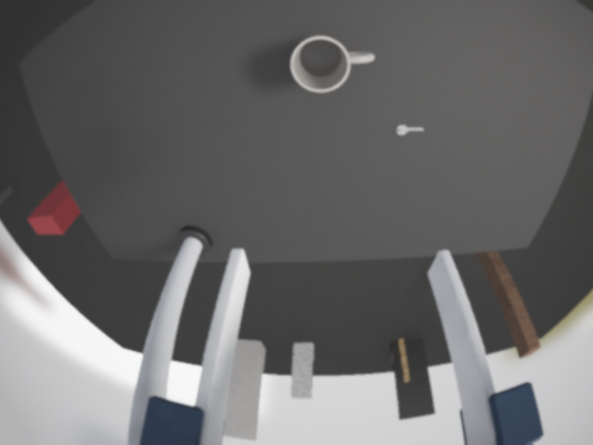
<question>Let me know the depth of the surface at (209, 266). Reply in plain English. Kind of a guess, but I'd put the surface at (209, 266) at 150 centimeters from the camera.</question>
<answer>Roughly 198.2 centimeters from the viewpoint.</answer>
